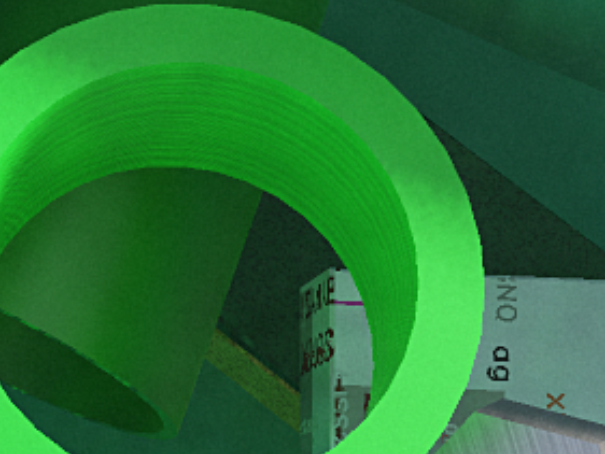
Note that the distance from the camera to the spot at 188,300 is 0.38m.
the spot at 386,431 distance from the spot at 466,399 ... 0.085m
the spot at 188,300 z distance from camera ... 0.38m
